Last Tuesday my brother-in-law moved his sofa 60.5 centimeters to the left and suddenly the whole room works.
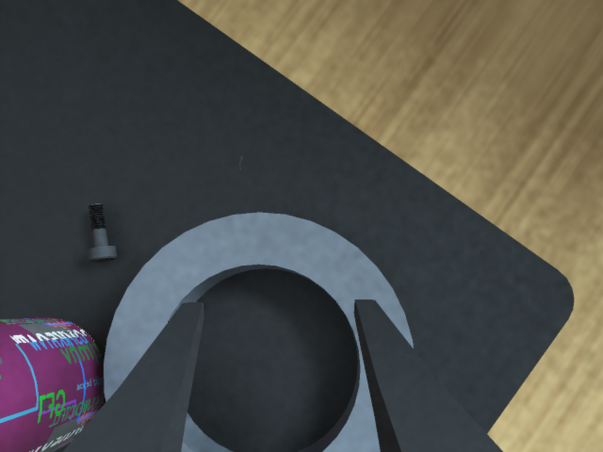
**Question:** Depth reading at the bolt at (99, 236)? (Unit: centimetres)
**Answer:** 23.4 centimeters

